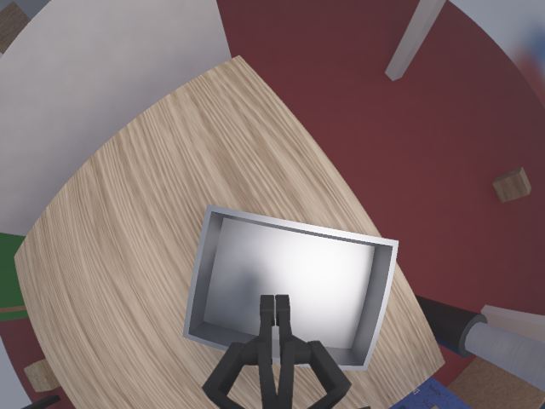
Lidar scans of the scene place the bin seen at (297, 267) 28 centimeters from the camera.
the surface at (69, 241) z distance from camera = 30.6 centimeters.
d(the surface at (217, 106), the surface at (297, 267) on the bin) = 28.4 centimeters.
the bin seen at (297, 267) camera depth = 28 centimeters.
